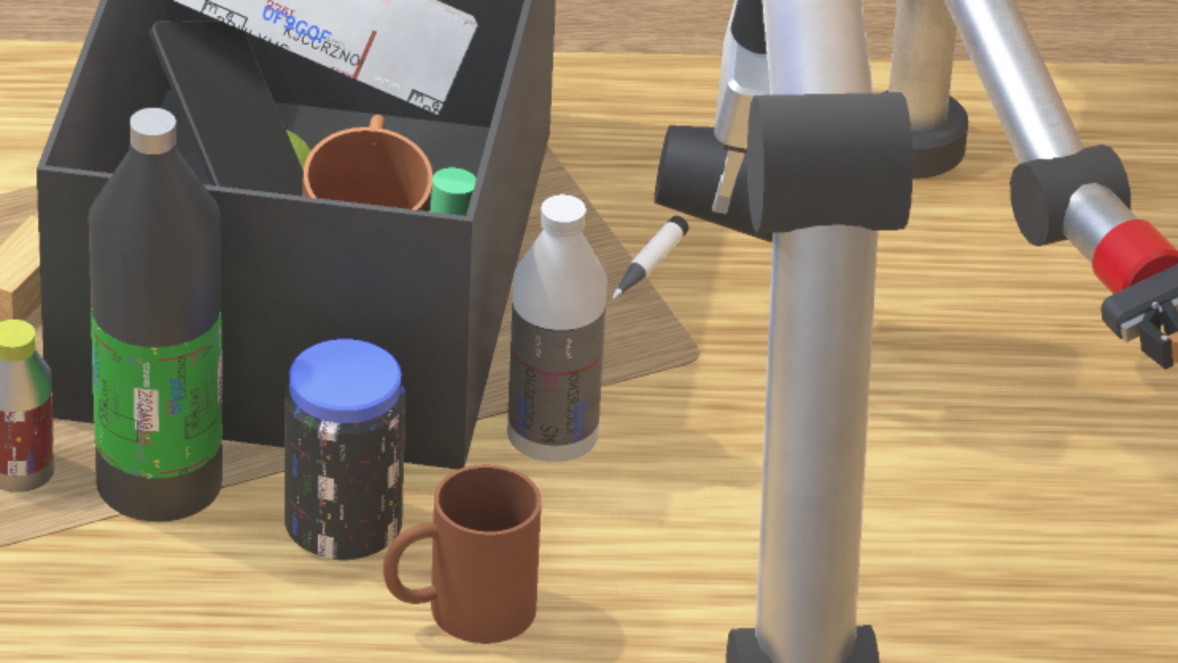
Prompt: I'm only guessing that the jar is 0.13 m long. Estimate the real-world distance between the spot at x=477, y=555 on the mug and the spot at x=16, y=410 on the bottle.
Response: A string stretched from the spot at x=477, y=555 on the mug to the spot at x=16, y=410 on the bottle would measure 0.35 m.

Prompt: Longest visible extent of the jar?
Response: The overall length of the jar works out to 0.15 m.

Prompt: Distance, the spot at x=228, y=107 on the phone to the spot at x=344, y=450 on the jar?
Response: Going straight from the spot at x=228, y=107 on the phone to the spot at x=344, y=450 on the jar covers 0.3 m.

